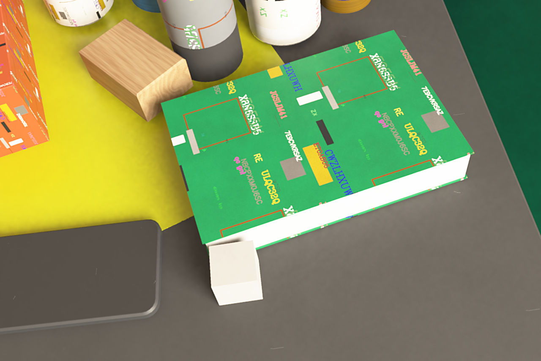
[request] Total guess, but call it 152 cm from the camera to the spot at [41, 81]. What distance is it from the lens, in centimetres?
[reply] 57 centimeters
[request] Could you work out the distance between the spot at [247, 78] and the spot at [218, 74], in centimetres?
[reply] 5 centimeters
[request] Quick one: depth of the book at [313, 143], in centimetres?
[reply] 45.7 centimeters
